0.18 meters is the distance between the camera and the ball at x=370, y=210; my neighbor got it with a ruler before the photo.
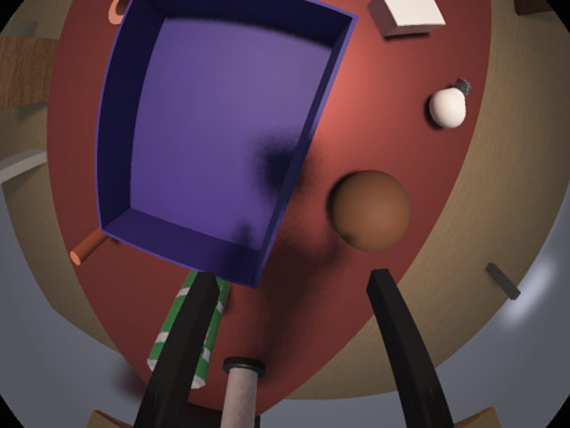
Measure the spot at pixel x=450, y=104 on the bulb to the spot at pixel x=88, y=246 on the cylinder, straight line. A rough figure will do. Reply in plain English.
I get 0.51 meters.
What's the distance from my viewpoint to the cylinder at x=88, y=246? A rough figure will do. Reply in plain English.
0.21 meters from the camera.
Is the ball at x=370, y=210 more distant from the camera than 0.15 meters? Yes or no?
Yes.
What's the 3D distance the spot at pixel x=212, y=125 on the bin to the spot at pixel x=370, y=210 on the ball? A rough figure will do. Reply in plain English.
It comes to 0.2 meters.
